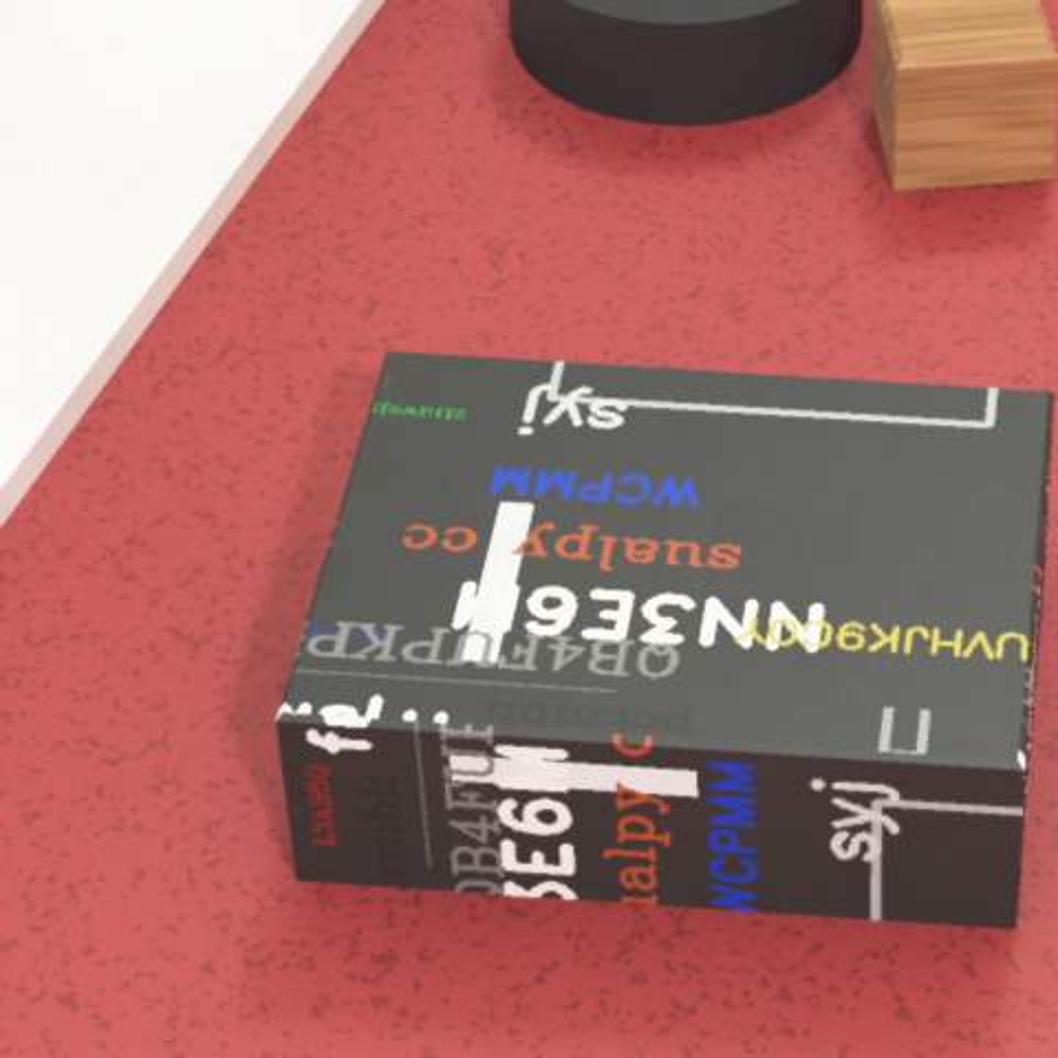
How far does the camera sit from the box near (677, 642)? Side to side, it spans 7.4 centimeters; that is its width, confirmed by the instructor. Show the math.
Real size ~ 7.4 cm (from the question)
Edges: (310, 611), (1036, 660)
Size in pixels = sqrt((1036 - 310)**2 + (660 - 611)**2) = 728 px
Focal length ~ 3780 px
Depth = focal length * real size / size in pixels = 3780 * 7.4 / 728 = 38.4 cm
